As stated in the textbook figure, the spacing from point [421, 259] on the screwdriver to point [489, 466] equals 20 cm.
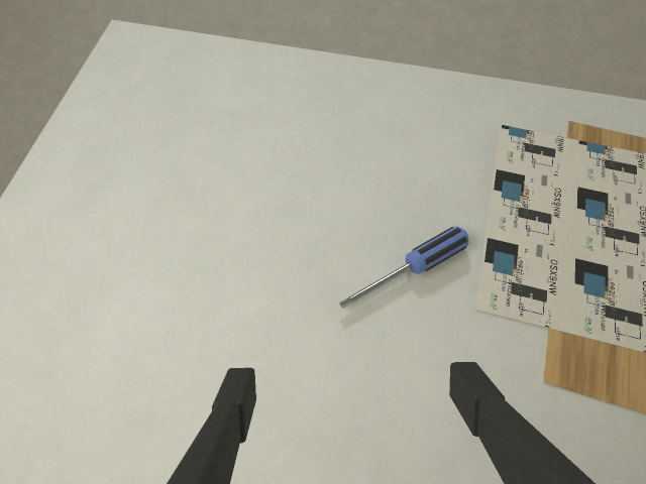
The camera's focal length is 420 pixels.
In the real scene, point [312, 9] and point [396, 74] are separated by 177 cm, point to point.
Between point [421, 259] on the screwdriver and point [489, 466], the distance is 20 cm.
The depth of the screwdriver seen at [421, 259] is 44 cm.
